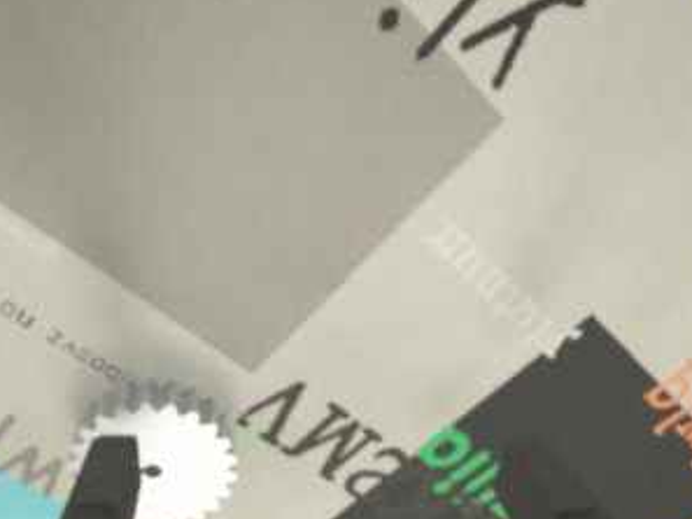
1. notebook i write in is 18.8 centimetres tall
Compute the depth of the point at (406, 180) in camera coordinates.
13.9 centimetres
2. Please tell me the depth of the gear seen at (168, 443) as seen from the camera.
13.8 centimetres
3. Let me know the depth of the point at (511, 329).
16.2 centimetres
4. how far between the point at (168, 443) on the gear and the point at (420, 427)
7.5 centimetres
